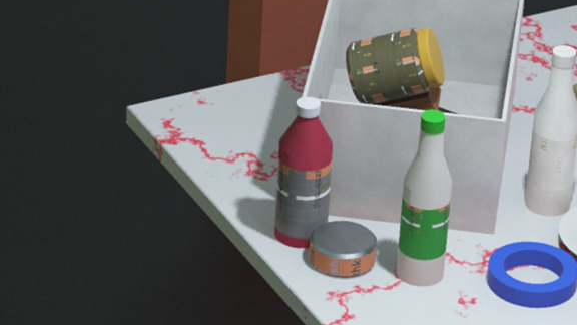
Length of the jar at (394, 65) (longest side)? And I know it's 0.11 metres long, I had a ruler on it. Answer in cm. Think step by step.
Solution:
True size ≈ 11.0 cm (your figure)
No estimate is needed, so the answer is 11.0 cm.
